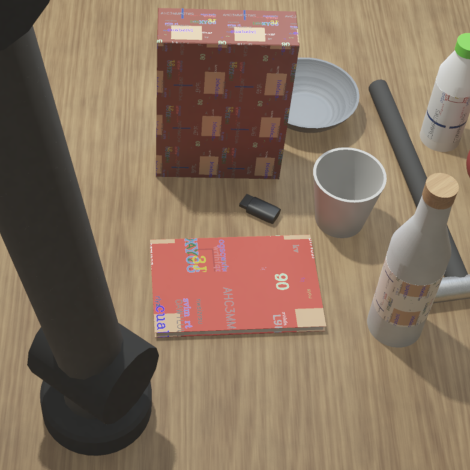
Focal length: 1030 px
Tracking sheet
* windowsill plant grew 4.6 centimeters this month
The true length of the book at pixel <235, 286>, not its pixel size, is 18.4 centimeters.
